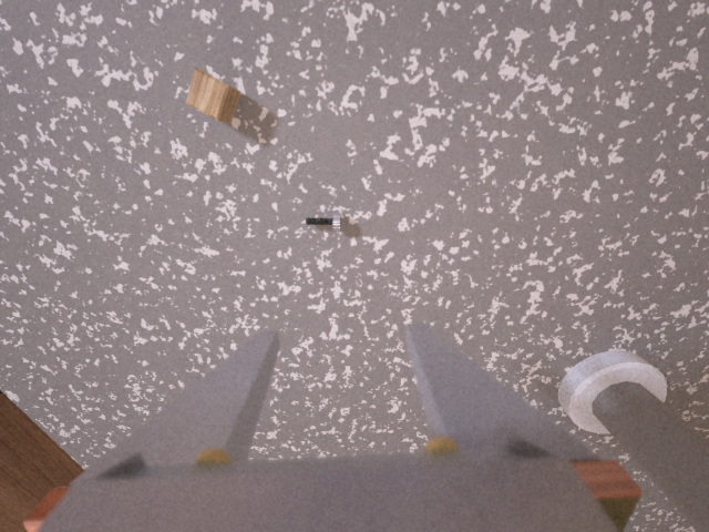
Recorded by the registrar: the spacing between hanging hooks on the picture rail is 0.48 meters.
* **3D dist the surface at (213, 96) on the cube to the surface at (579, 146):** 0.26 meters.
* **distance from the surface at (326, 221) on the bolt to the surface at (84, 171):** 0.19 meters.
